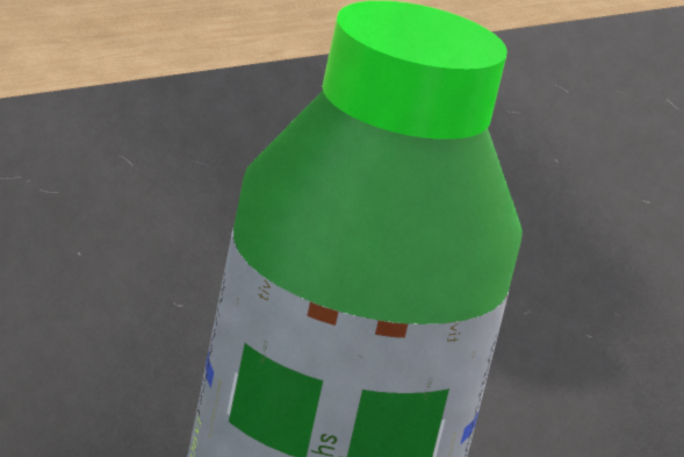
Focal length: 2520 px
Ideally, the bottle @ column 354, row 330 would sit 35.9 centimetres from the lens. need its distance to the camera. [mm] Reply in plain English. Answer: Roughly 430 millimetres from the viewpoint.
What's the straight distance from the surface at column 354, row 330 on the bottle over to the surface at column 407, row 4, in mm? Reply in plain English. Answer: Just about 60 millimetres.
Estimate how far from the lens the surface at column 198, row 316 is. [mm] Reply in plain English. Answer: Around 558 millimetres.
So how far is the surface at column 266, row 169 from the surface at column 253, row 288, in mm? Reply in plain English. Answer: Somewhere around 21 millimetres.
